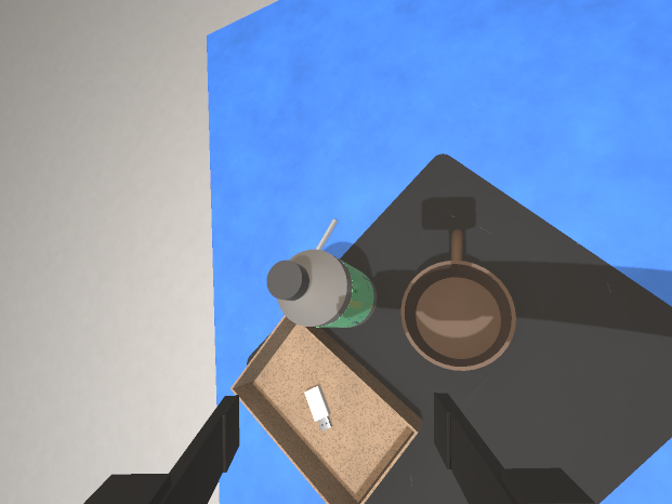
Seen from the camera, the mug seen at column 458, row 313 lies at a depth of 0.35 m.
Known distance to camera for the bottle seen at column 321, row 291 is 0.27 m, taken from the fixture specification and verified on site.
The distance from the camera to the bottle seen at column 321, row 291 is 0.27 m.
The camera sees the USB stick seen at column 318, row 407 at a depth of 0.37 m.
